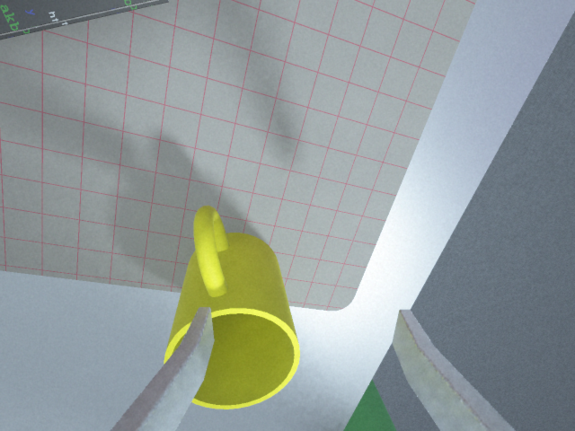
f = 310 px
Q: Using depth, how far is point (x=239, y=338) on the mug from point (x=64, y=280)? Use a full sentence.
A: From point (x=239, y=338) on the mug to point (x=64, y=280) it is 126 mm.
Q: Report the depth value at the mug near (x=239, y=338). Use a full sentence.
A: Measured from the camera, the mug near (x=239, y=338) is 211 mm away.
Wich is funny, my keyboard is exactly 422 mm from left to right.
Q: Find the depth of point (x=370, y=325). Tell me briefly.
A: Point (x=370, y=325) sits 272 mm from the camera.
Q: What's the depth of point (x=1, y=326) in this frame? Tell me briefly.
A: Point (x=1, y=326) sits 217 mm from the camera.
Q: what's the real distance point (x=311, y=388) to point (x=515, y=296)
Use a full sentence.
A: A straight line from point (x=311, y=388) to point (x=515, y=296) would be 1256 mm long.
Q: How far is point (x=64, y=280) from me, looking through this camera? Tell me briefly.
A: Measured from the camera, point (x=64, y=280) is 211 mm away.
